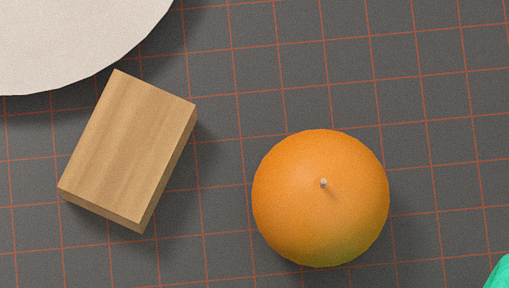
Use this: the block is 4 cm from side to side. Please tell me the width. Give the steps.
Physical size ≈ 4.0 cm (given)
Answer: 4.0 cm
